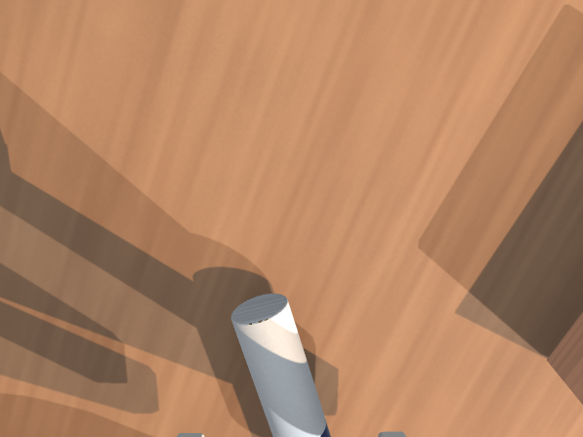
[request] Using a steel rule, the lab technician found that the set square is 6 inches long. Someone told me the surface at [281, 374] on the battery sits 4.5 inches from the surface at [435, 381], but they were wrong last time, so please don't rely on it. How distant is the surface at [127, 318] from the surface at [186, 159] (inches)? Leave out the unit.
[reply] 1.8
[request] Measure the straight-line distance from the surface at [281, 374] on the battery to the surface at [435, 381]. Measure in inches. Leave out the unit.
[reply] 1.8
